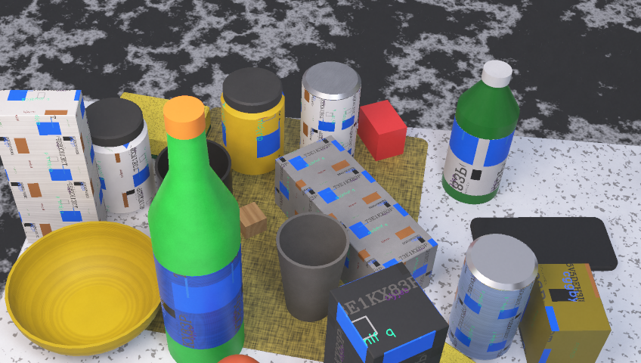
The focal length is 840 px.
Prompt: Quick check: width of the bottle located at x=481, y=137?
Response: 66mm

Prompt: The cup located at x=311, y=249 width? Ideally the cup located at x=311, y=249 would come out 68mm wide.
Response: 62mm

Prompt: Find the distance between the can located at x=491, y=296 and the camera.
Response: 756mm

